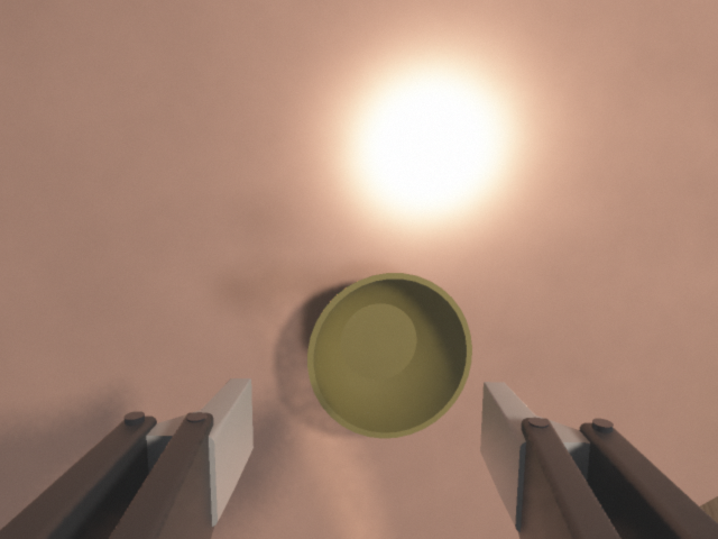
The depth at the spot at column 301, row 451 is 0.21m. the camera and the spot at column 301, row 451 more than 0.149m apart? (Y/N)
Y
